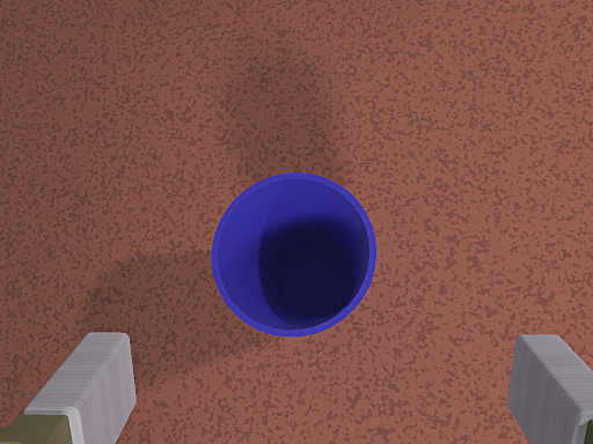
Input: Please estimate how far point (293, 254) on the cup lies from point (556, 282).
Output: 16.1 cm
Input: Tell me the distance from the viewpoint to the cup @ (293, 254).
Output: 31.9 cm
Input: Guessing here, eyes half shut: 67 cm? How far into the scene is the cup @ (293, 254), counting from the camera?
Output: 31.9 cm
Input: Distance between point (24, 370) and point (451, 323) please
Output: 28.4 cm
